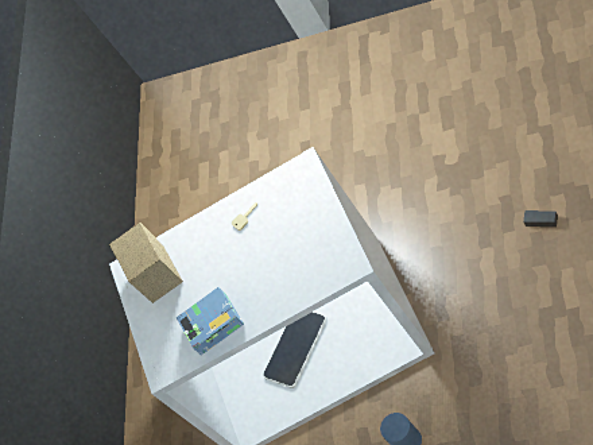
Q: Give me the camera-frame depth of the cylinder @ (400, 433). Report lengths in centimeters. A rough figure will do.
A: About 192 cm
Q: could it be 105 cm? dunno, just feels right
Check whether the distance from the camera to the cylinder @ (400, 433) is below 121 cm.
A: Nope
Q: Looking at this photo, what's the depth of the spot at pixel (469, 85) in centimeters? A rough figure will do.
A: About 227 cm
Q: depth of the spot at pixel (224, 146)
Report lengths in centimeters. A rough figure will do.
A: About 243 cm
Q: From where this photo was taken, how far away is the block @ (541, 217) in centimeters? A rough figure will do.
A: About 206 cm
